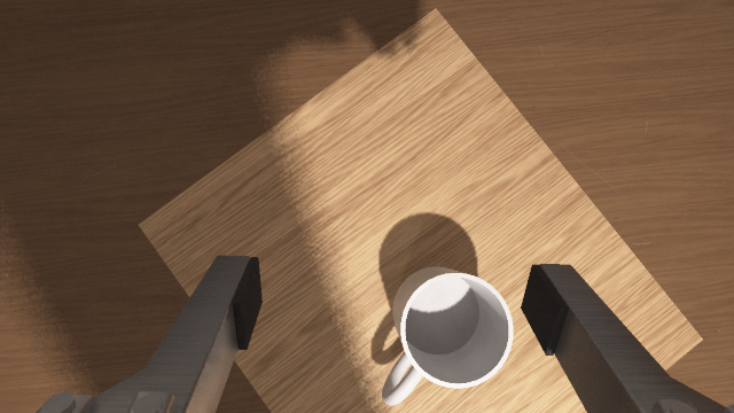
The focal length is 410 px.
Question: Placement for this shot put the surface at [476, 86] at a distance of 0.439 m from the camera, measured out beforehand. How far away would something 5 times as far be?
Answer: That would be 2.195 m.

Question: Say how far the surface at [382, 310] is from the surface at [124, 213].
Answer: It comes to 0.283 m.

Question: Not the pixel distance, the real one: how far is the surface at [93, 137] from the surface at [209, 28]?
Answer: It comes to 0.167 m.

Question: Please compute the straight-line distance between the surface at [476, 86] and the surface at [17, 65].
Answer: 0.488 m

